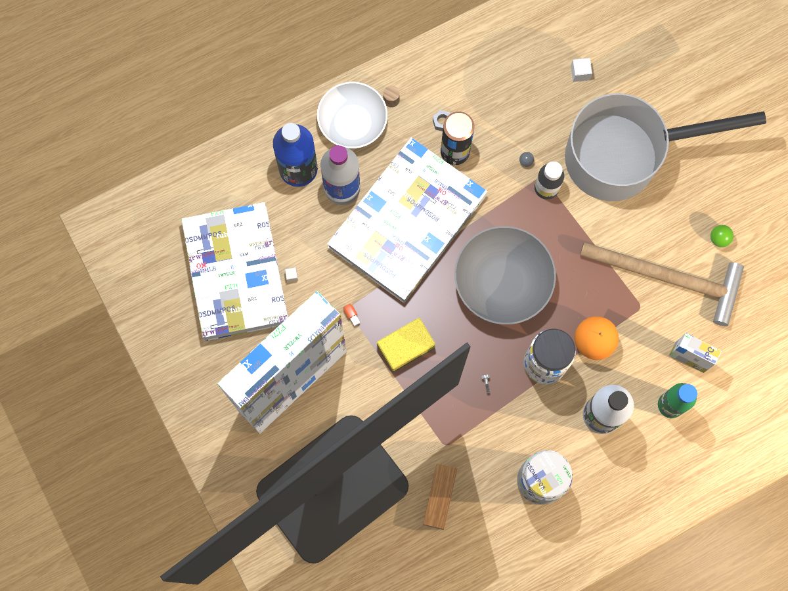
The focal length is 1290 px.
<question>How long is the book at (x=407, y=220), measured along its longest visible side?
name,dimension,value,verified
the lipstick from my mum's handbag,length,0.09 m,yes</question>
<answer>0.25 m</answer>
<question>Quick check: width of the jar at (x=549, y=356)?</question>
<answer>0.07 m</answer>
